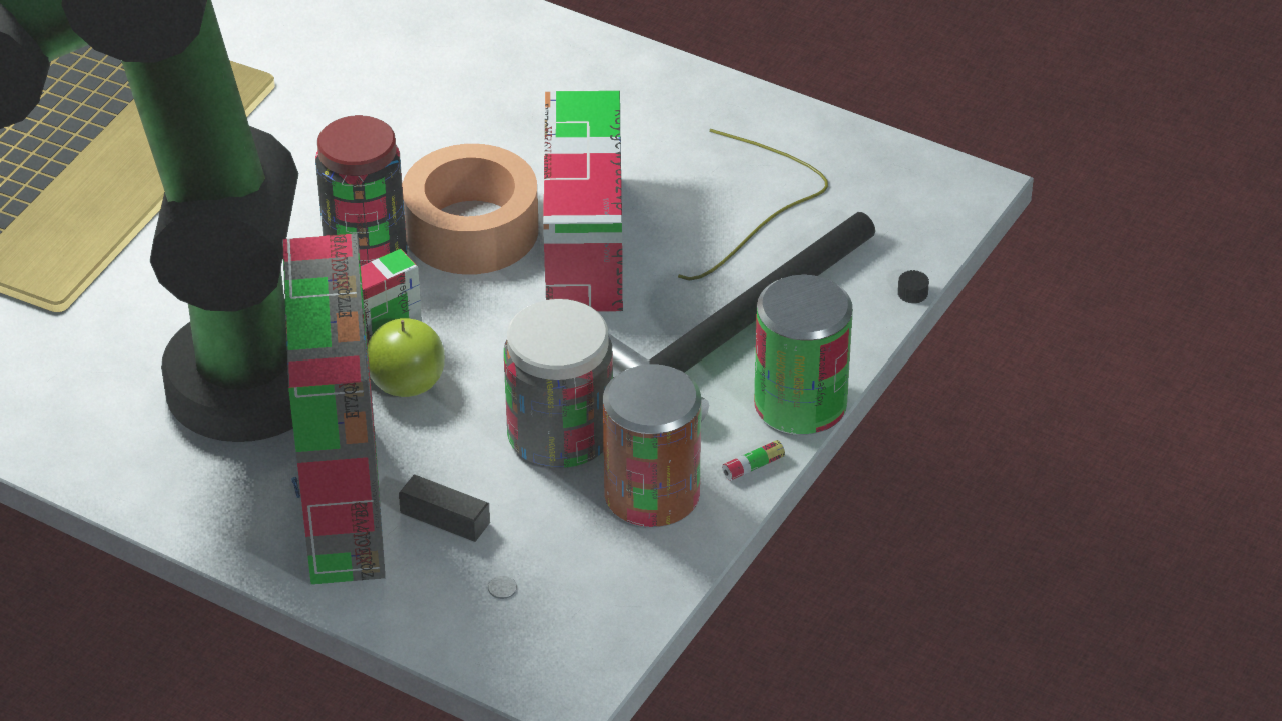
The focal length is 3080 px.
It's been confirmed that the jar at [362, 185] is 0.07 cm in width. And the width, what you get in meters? It looks closer to 0.07 meters, so I'd double-check that 0.07 cm.
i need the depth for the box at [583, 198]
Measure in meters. About 2.49 meters
